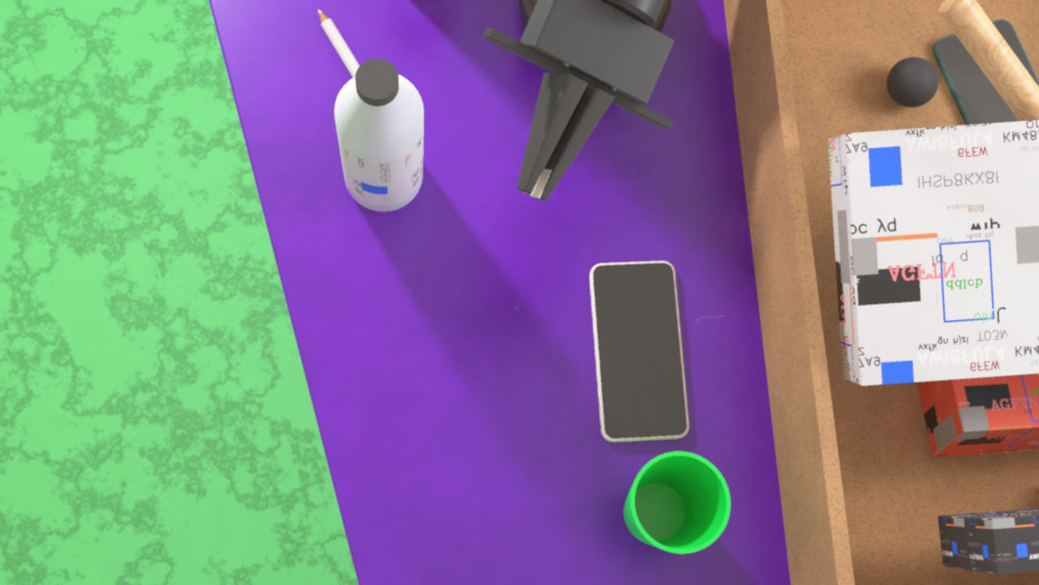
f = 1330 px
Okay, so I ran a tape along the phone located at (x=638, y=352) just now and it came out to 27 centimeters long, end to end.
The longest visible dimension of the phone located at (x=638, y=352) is 27 centimeters.
